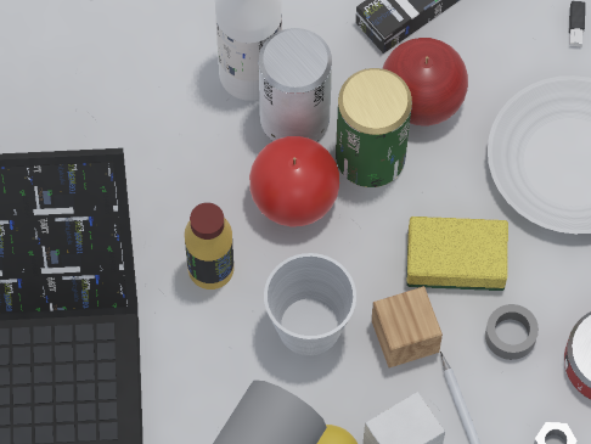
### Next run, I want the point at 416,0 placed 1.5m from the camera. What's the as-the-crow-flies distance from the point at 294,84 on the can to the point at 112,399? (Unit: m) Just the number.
0.33

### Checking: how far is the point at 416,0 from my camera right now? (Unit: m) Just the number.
2.18

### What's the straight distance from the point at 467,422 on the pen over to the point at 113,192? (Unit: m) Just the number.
0.38

